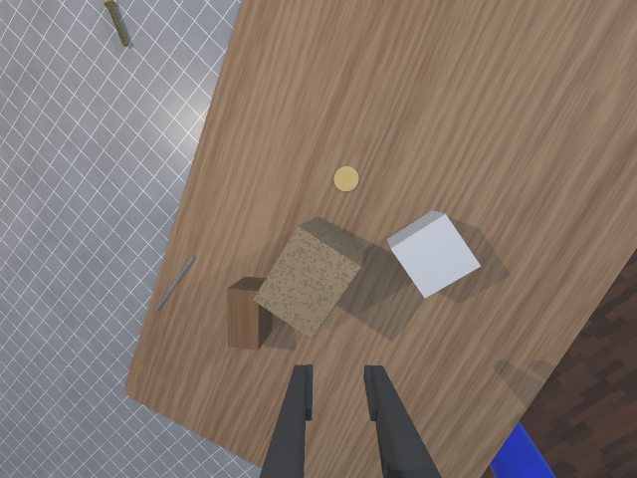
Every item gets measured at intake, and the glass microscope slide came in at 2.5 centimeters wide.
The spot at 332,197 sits 28 centimeters from the camera.
